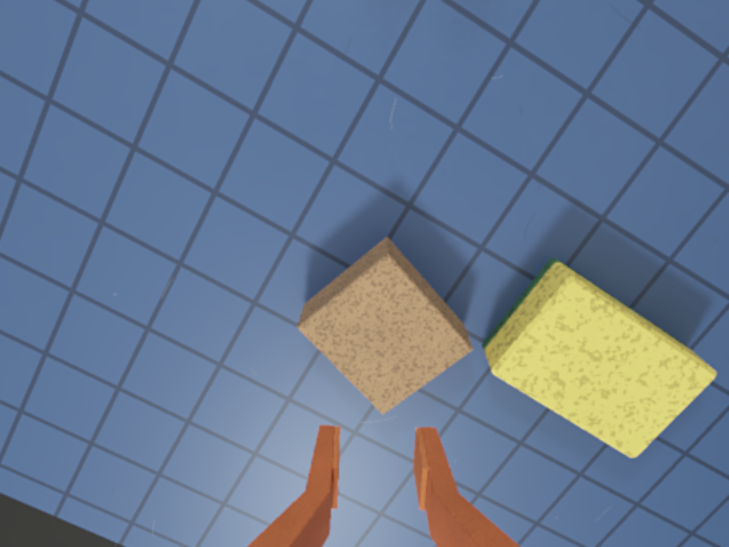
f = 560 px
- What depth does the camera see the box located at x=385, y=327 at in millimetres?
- approximately 272 mm
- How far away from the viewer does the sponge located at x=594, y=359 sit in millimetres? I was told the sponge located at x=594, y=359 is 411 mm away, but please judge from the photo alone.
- approximately 275 mm
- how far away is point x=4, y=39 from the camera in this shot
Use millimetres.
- approximately 261 mm
